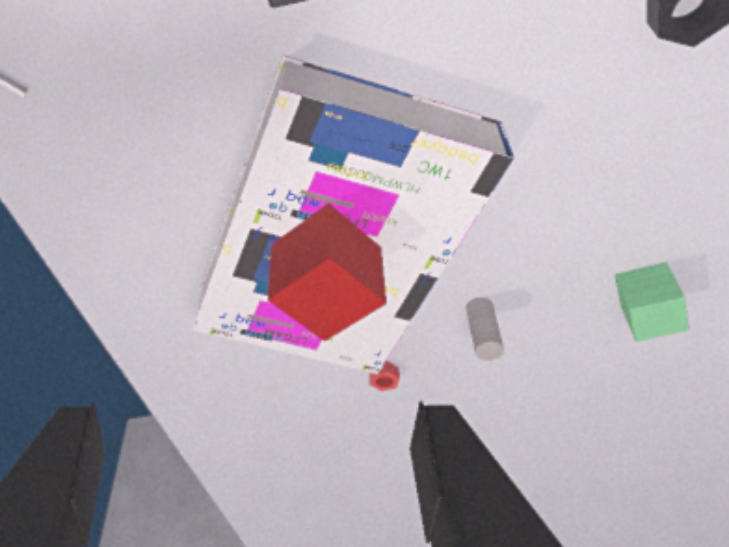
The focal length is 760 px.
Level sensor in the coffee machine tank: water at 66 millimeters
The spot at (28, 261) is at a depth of 1600 millimeters.
